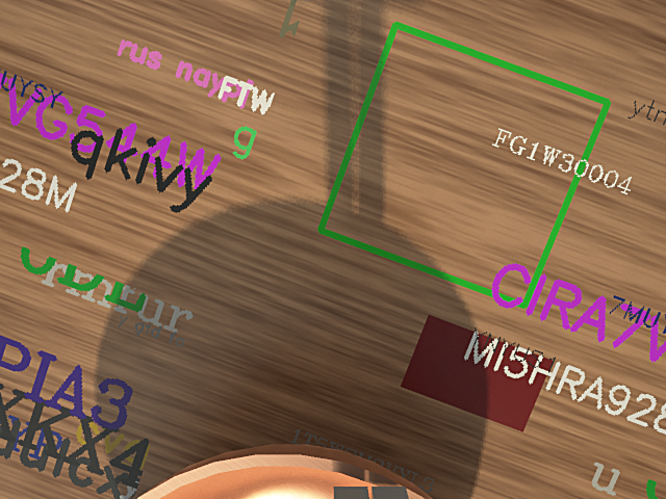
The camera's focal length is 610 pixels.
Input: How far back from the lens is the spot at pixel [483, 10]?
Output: 7.3 inches
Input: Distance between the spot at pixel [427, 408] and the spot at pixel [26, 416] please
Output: 5.3 inches
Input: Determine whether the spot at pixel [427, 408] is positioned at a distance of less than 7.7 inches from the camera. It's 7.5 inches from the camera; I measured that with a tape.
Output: yep
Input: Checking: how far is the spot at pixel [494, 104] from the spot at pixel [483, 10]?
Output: 1.1 inches
